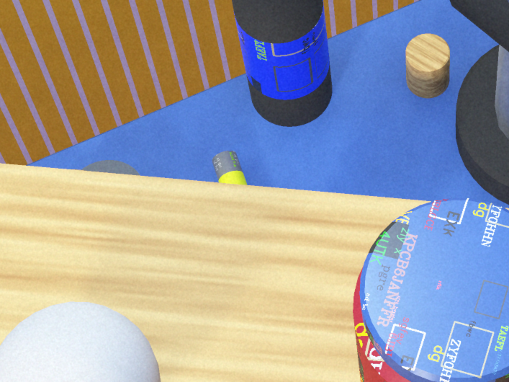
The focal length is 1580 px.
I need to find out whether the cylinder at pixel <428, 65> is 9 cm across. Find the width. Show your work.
Depth ~ 112.3 cm
Edges: (406, 65), (449, 65)
Size in the image = 449 - 406 = 43 px
True size = depth * size in the image / focal length = 112.3 * 43 / 1580 = 3.1 cm
